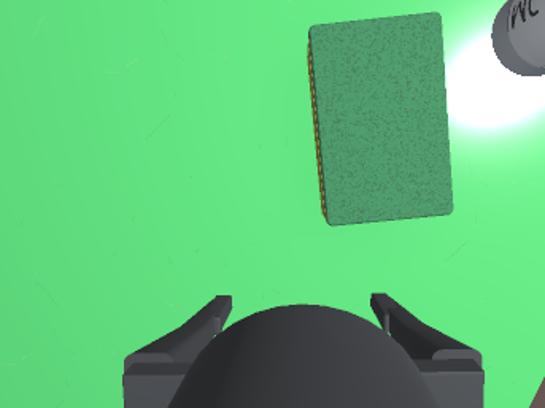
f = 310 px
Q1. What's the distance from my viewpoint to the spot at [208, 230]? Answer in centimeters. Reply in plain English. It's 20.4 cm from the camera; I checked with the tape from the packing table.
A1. That's 20.4 cm.

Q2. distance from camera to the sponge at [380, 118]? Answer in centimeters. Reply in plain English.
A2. 15.1 cm from the camera.

